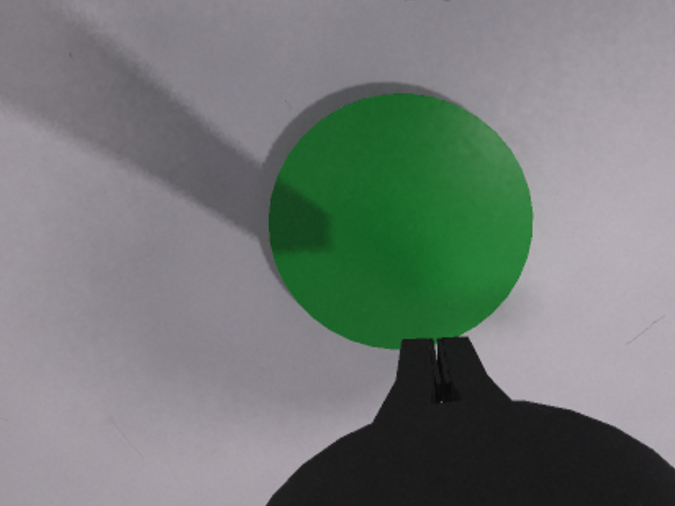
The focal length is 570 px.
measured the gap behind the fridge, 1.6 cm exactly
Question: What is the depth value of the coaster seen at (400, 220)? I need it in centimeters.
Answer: Around 19.8 cm.

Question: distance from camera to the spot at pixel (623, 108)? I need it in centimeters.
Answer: The camera is 18.4 cm from the spot at pixel (623, 108).

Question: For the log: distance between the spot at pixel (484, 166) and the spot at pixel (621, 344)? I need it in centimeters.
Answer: That's roughly 8.8 cm.

